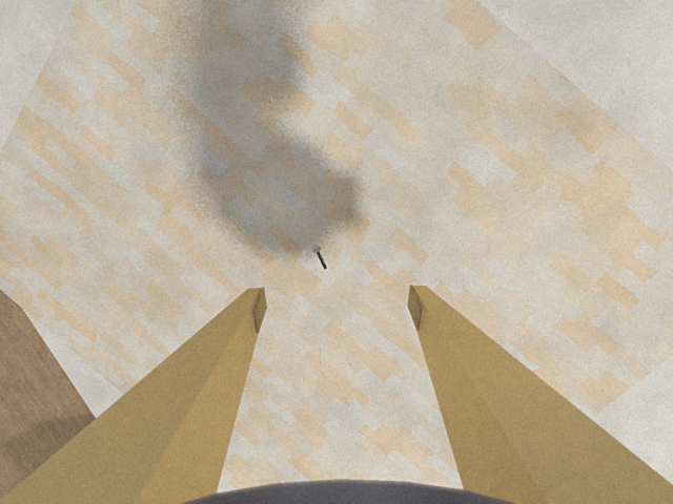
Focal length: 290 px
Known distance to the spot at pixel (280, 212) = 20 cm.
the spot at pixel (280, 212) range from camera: 20 cm
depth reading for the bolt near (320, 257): 19.8 cm
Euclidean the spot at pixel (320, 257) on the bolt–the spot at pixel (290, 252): 2.2 cm
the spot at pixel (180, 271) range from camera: 21.7 cm
